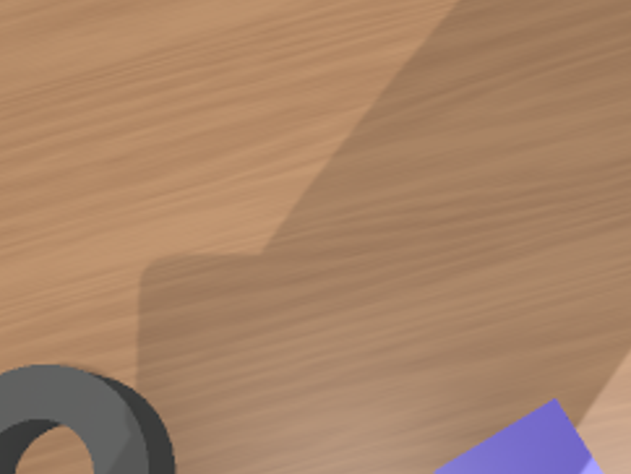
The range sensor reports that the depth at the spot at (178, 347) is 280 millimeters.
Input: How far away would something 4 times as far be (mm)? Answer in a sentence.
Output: That comes to 1120 millimeters.
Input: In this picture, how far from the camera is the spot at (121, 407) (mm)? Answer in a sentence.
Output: The spot at (121, 407) is at a depth of 254 millimeters.
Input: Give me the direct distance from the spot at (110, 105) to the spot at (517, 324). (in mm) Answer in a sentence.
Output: The vector from the spot at (110, 105) to the spot at (517, 324) has a length of 169 millimeters.
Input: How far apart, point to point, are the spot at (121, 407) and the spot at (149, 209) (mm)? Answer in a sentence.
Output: In the real scene, the spot at (121, 407) and the spot at (149, 209) are separated by 75 millimeters, point to point.
